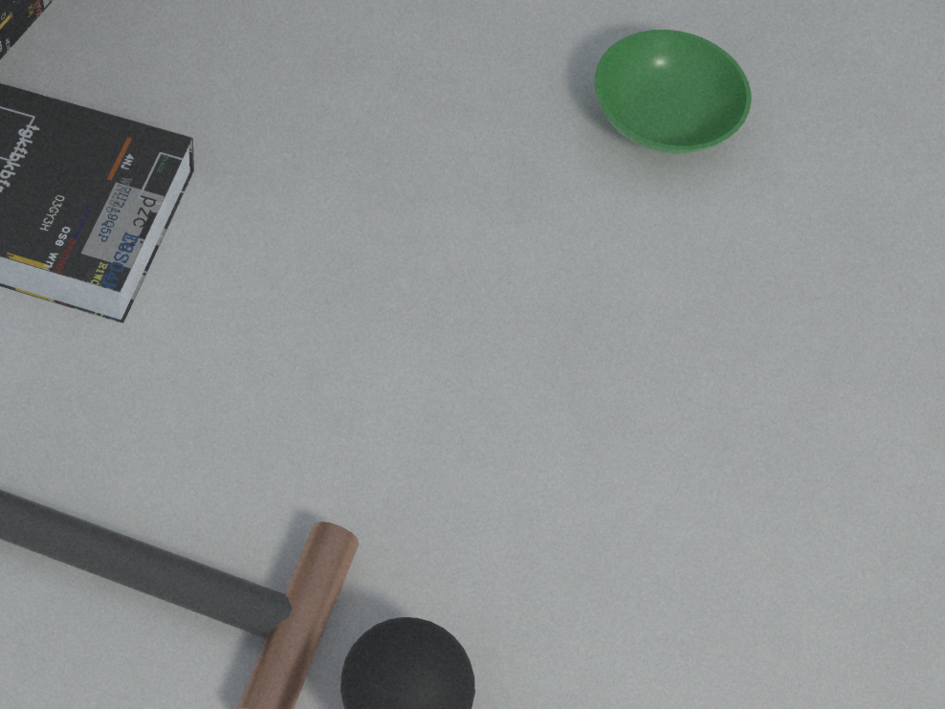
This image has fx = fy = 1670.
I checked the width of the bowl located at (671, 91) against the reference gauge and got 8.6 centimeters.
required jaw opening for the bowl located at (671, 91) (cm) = 8.6
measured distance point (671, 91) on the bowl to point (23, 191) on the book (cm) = 37.8
